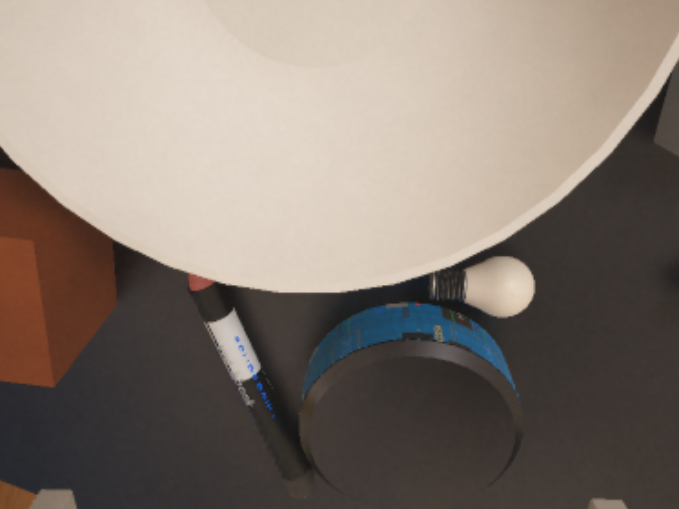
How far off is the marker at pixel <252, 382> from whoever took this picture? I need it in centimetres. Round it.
around 24 cm
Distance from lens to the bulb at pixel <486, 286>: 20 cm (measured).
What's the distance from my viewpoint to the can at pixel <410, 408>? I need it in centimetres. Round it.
around 20 cm
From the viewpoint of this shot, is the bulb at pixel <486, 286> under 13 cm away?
no
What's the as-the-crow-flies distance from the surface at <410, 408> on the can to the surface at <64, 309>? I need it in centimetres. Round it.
around 12 cm
